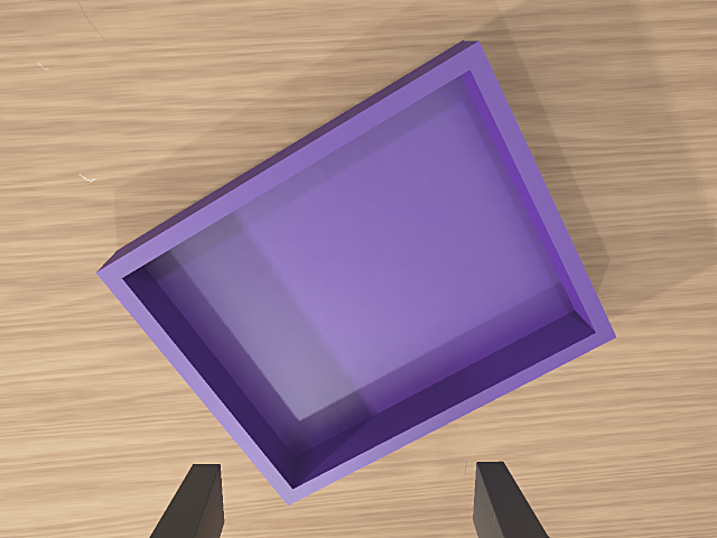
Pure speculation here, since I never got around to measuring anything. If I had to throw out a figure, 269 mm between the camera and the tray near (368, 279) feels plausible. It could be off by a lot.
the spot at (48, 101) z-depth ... 193 mm
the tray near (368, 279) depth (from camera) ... 220 mm
